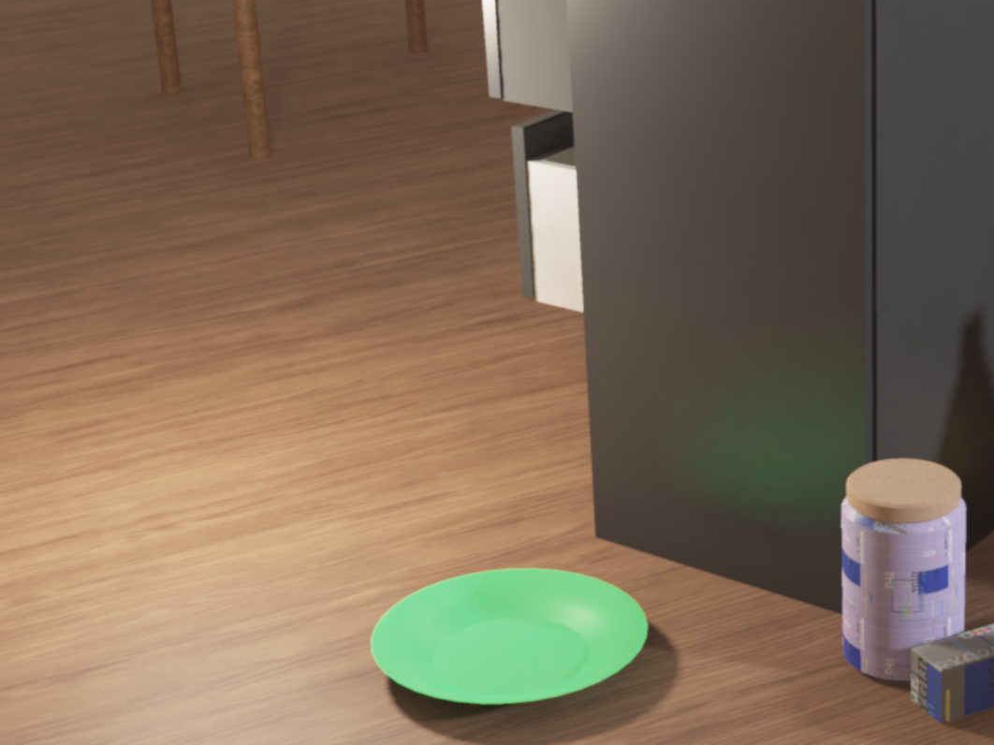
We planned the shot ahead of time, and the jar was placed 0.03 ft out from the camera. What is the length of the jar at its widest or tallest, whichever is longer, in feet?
I make the jar about 0.5 ft.
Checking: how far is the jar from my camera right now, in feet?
That 0.03 ft doesn't fit this picture. I'd estimate 5.3 ft.
